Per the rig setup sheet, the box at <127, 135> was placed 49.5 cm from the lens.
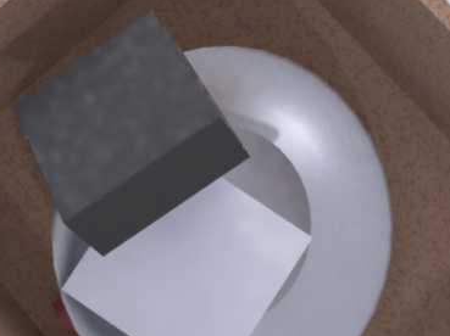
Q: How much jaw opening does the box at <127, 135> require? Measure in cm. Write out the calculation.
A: Distance = 49.5 cm (given)
Edge pixels: (48, 187), (202, 82)
Apparent size = √((202 − 48)² + (187 − 82)²) = 186 px
Focal length ≈ 1000 px
Actual size = distance × apparent size / focal length = 49.5 × 186 / 1000 = 9.2 cm
